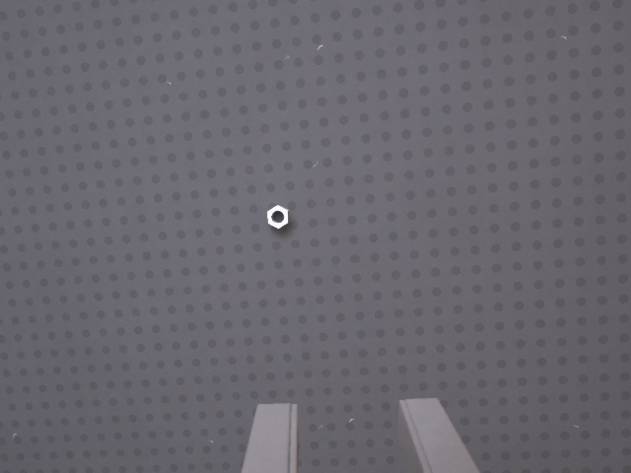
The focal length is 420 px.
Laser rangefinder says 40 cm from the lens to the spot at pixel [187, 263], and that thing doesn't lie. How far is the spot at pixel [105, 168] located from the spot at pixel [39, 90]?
9 cm
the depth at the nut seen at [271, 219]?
38 cm
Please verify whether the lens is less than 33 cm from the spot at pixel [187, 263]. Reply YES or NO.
NO
